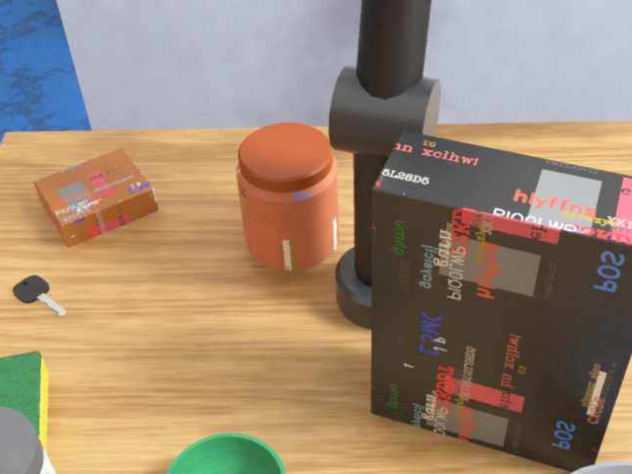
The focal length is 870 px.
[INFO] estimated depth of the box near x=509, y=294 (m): 0.501
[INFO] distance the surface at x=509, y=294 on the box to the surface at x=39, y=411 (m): 0.347
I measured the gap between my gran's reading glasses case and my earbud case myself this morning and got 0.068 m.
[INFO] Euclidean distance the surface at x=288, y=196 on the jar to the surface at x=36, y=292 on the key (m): 0.234
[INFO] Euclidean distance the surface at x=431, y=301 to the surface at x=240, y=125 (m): 0.753
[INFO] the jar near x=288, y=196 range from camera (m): 0.683
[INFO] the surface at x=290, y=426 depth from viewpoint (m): 0.631
